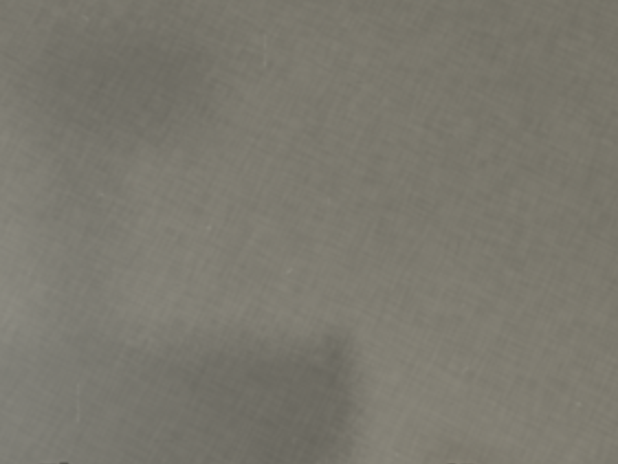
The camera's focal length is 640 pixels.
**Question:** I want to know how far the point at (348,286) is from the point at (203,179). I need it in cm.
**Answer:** 8.5 centimetres

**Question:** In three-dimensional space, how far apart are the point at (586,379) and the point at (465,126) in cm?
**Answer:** 13 centimetres

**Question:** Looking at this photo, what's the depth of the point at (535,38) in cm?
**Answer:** 31.9 centimetres

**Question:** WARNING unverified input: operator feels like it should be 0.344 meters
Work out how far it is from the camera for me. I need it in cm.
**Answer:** 31.9 centimetres

